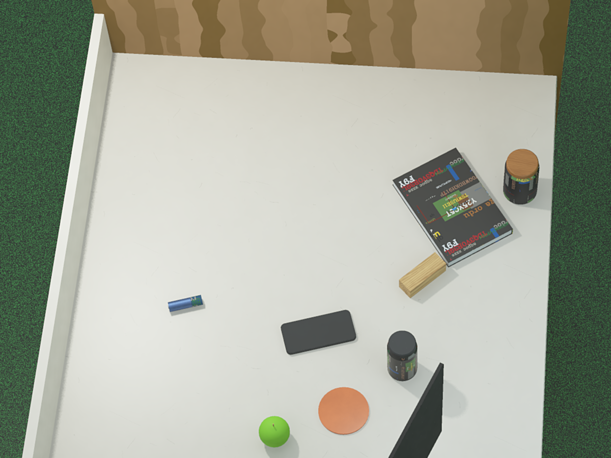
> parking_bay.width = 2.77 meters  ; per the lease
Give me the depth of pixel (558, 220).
It's 5.41 meters away.
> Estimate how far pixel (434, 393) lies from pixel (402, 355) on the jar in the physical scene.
Close to 0.31 meters.
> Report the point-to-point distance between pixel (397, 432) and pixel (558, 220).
About 1.34 meters apart.
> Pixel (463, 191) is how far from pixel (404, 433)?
Looks like 0.82 meters.
